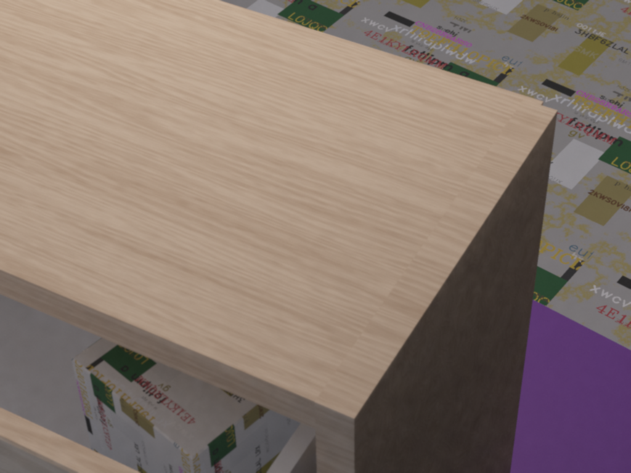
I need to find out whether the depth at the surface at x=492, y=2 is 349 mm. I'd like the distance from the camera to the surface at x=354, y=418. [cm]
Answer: 49.6 centimeters from the camera.
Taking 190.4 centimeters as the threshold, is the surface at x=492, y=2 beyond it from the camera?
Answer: yep
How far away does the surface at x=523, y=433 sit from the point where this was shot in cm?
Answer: About 91.4 centimeters from the camera.
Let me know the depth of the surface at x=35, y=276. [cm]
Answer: 55 centimeters, roughly.
